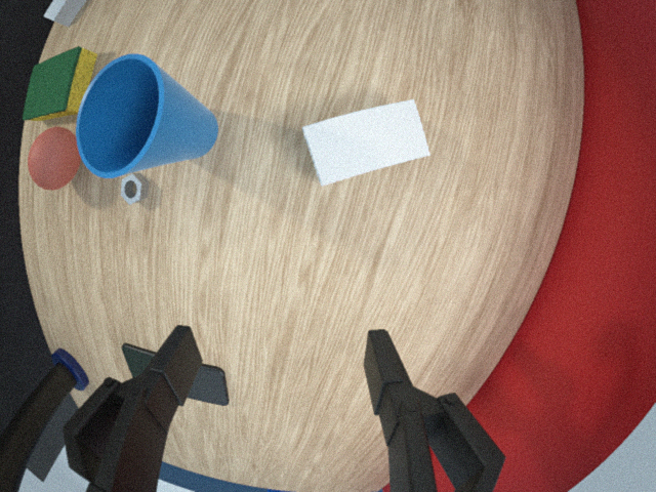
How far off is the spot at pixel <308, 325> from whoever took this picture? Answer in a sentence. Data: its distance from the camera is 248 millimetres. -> The camera is 248 millimetres from the spot at pixel <308, 325>.
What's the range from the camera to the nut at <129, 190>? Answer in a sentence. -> The depth is 189 millimetres.
